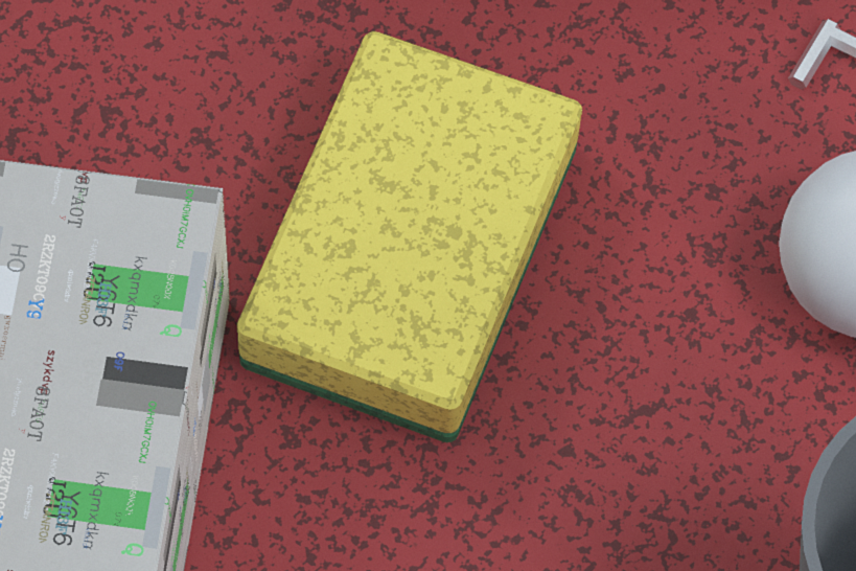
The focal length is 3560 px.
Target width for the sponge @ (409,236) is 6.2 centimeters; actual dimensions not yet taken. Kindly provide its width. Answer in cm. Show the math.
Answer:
Distance ≈ 96.3 cm
Opposite edges: (298, 188), (522, 281)
Size in the image = √((522 − 298)² + (281 − 188)²) = 243 px
Real size = distance × size in the image / focal length = 96.3 × 243 / 3560 = 6.6 cm
